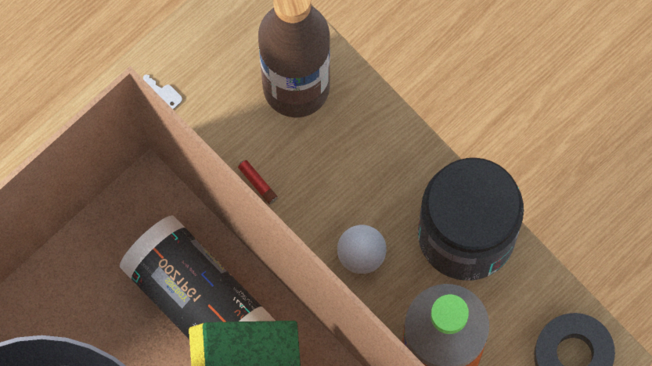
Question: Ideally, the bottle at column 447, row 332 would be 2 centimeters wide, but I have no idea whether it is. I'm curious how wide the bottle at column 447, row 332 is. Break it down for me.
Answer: Depth ≈ 196.3 cm
Edge pixels: (416, 296), (479, 360)
Size in pixels = √((479 - 416)² + (360 - 296)²) = 90 px
Focal length ≈ 2390 px
Actual size = depth · size in pixels / focal length = 196.3 · 90 / 2390 = 7.4 cm
